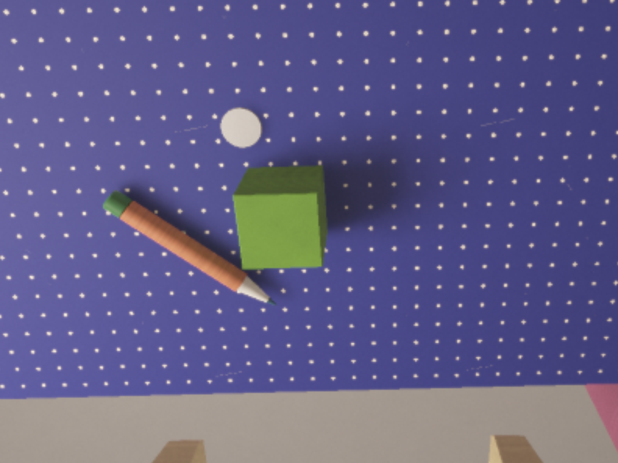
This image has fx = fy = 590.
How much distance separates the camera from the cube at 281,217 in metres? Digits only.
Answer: 0.331
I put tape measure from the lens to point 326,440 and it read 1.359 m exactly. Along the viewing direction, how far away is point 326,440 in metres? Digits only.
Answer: 1.359
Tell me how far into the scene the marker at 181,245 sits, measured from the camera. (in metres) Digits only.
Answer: 0.382
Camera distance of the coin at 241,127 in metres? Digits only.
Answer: 0.356
